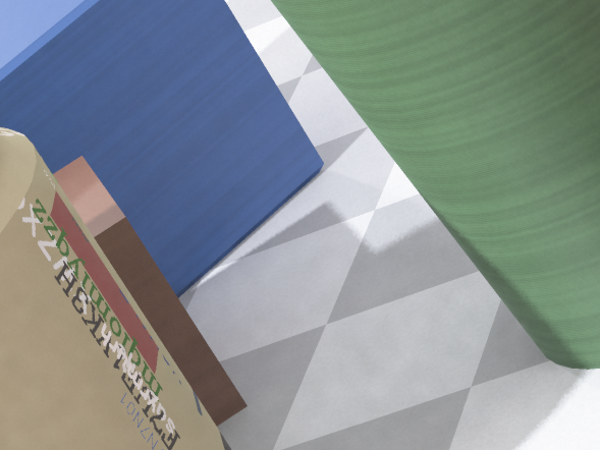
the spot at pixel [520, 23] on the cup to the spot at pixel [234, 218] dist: 0.174 metres
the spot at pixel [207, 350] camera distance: 0.582 metres
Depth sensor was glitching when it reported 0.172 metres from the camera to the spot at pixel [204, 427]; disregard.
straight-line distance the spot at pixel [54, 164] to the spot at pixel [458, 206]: 0.137 metres
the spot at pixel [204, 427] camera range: 0.511 metres
